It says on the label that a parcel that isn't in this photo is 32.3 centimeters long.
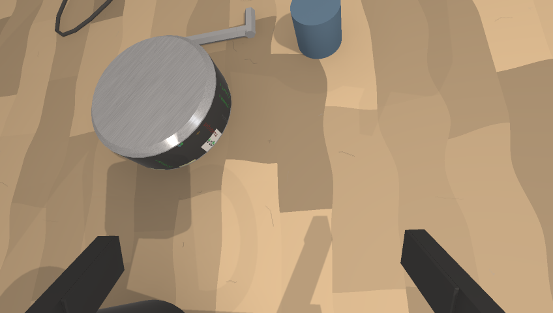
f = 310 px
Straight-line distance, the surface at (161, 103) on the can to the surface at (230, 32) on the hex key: 8 centimeters.
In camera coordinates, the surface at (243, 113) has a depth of 20.7 centimeters.
